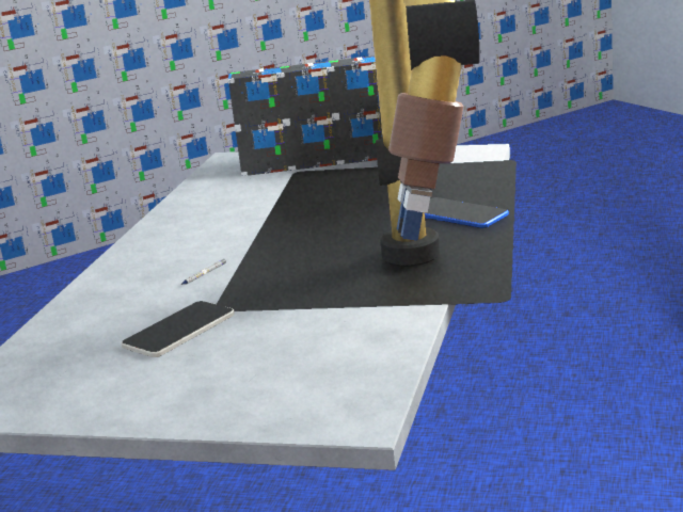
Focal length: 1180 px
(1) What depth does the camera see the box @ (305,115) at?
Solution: 2.3 m
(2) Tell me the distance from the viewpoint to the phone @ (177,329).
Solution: 1.66 m
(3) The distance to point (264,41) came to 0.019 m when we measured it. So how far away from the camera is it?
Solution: 0.019 m can't be right. It looks like about 4.92 m.
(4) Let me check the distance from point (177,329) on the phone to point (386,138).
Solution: 0.42 m
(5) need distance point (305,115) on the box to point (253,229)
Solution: 0.36 m
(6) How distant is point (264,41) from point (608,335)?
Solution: 2.09 m
